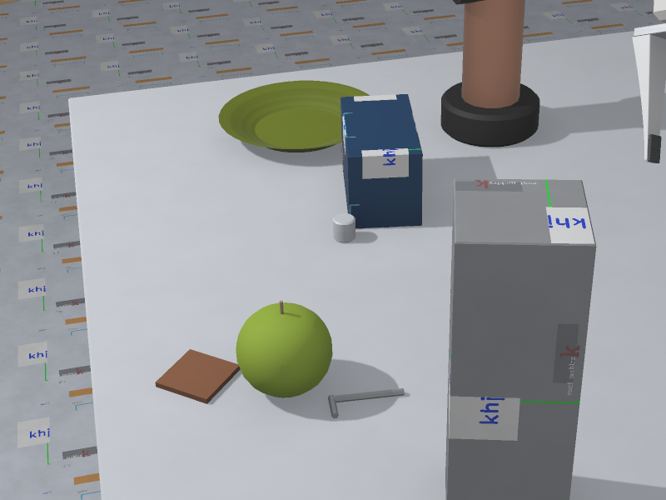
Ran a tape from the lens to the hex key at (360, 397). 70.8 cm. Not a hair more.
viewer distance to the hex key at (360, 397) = 70.8 cm
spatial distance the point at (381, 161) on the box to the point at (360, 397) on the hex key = 21.7 cm
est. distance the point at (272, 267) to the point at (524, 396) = 33.1 cm
